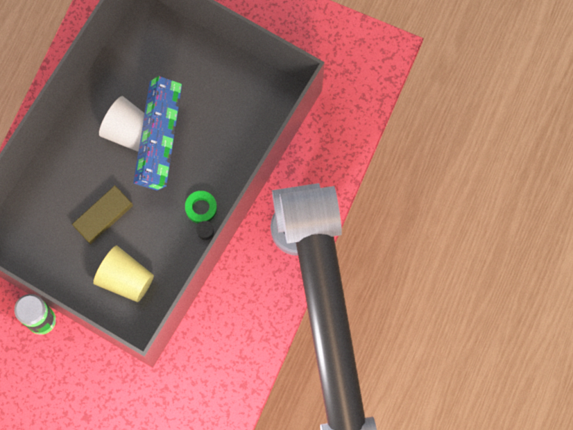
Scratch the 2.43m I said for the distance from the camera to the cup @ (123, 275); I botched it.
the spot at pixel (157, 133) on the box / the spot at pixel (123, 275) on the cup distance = 0.26m.
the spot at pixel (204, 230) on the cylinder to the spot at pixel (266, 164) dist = 0.18m.
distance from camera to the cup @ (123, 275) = 2.64m.
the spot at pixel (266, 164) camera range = 2.64m.
